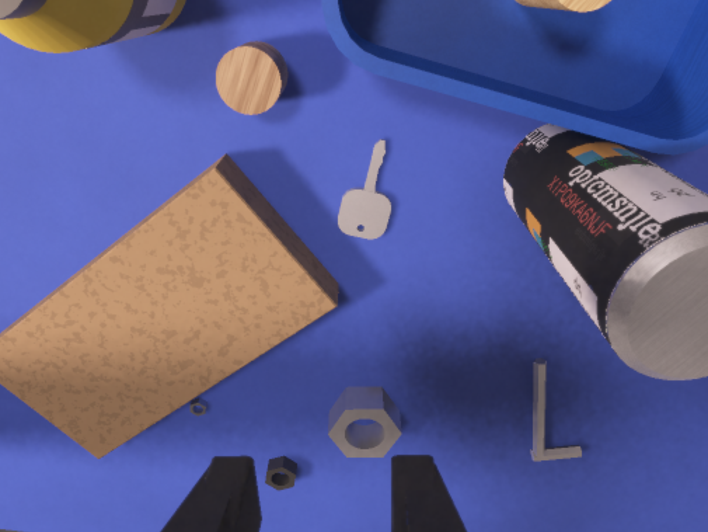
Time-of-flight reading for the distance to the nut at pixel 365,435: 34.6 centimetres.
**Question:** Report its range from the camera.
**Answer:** 34.6 centimetres

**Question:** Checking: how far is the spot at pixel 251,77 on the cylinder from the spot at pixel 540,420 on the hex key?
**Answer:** 26.5 centimetres

